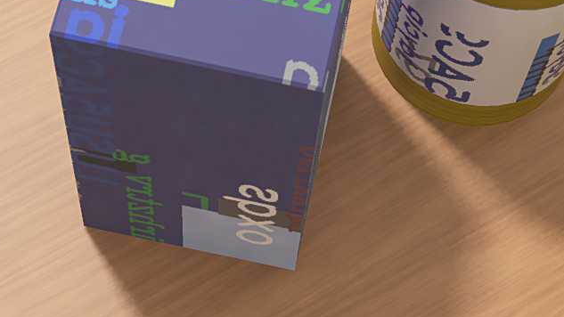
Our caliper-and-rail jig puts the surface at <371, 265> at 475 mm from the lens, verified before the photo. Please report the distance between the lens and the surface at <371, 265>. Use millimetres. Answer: 475
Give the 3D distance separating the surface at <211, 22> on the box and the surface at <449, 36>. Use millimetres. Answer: 102
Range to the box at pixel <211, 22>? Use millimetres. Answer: 365
